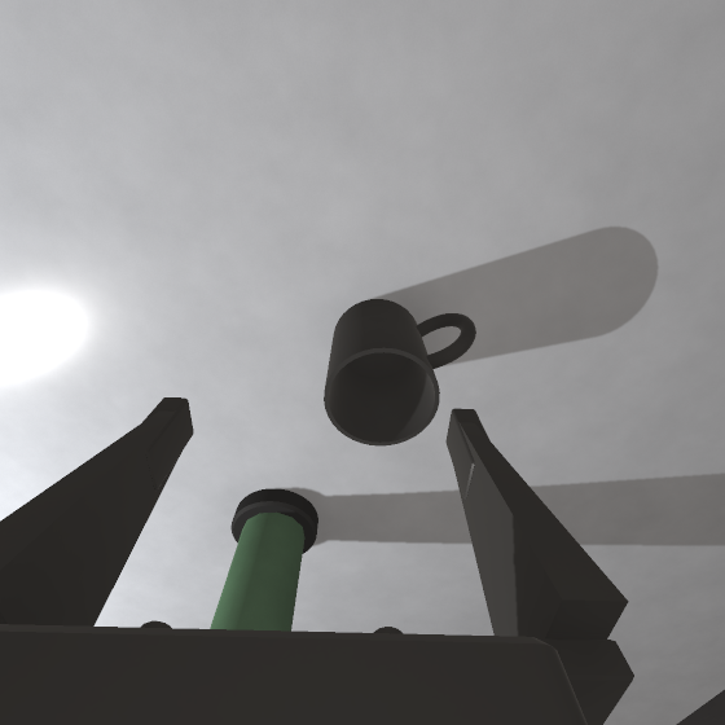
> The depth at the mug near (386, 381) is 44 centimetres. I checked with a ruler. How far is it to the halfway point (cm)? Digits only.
22
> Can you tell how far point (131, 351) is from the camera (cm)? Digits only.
44
